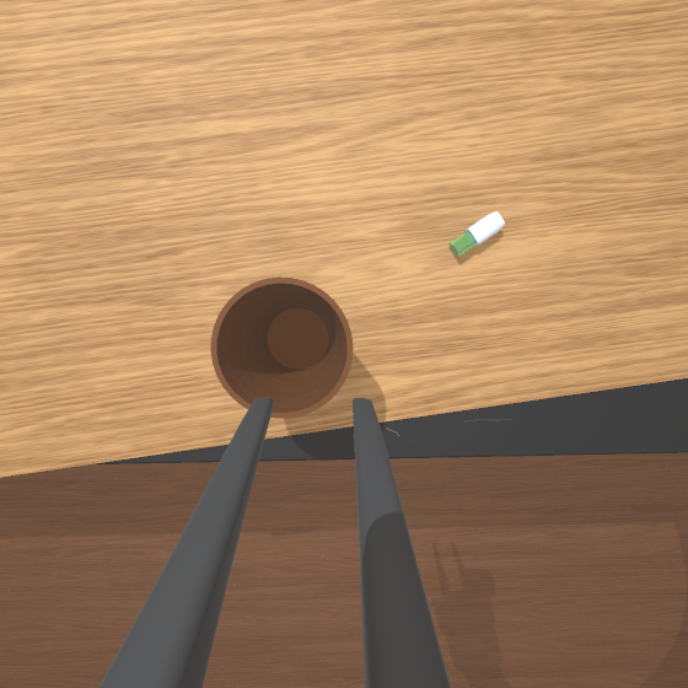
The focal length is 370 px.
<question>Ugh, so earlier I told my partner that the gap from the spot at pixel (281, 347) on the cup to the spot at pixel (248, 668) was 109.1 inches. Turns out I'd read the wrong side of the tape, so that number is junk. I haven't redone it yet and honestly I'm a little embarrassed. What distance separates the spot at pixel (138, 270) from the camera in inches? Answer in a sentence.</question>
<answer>The distance between the lens and the spot at pixel (138, 270) is 10.6 inches.</answer>
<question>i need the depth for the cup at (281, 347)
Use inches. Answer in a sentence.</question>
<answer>The camera is separated from the cup at (281, 347) by 10.7 inches.</answer>
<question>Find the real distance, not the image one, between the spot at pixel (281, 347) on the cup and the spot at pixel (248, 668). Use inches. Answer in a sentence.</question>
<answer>The segment joining the spot at pixel (281, 347) on the cup and the spot at pixel (248, 668) has a length of 51.3 inches.</answer>
